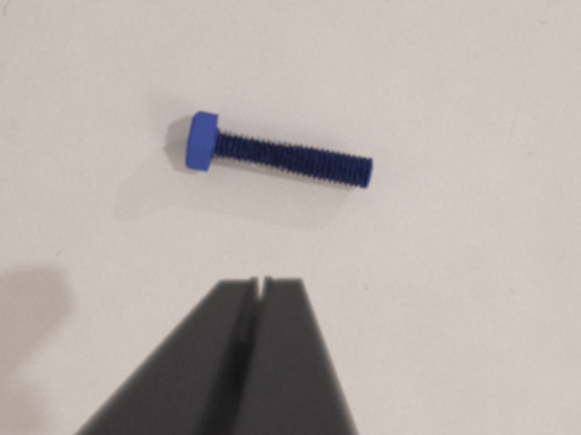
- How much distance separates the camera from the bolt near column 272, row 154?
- 224 mm
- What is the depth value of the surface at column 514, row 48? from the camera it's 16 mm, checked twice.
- I think there's been a mix-up: it looks like 260 mm, not 16 mm.
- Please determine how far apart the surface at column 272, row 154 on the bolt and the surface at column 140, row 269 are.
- 60 mm
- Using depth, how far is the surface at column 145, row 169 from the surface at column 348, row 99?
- 80 mm
